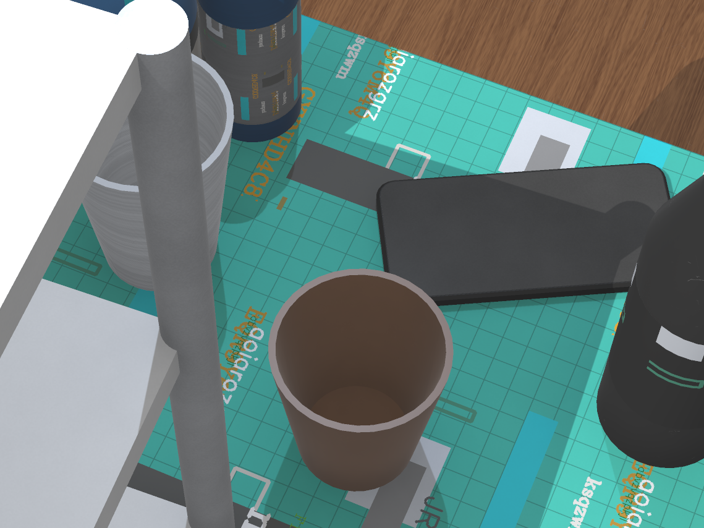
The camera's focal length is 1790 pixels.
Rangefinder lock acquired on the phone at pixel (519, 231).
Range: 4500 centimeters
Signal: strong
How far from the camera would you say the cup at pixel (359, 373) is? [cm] 80.9 centimeters
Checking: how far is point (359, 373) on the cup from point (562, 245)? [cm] 12.1 centimeters
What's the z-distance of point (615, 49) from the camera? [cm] 209.8 centimeters
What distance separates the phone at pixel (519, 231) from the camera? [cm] That 4500 centimeters doesn't fit this picture. I'd estimate 85.6 centimeters.
